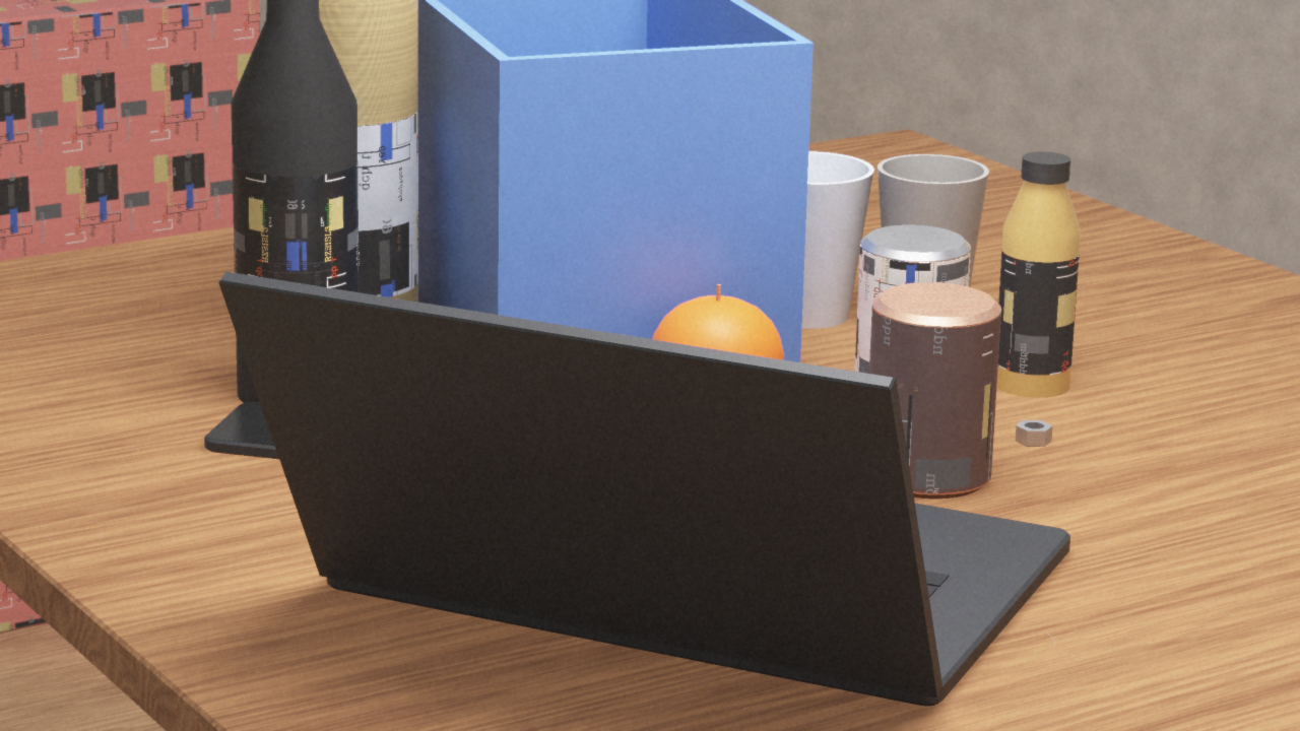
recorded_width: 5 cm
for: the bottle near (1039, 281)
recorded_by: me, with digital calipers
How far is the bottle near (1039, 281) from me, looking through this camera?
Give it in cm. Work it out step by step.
Physical span = 5.0 cm (your figure)
Edges: (1001, 272), (1077, 277)
Apparent span = √((1077 - 1001)² + (277 - 272)²) = 76 px
Focal length ≈ 3180 px
Distance = focal length × physical span / apparent span = 3180 × 5.0 / 76 = 209.2 cm
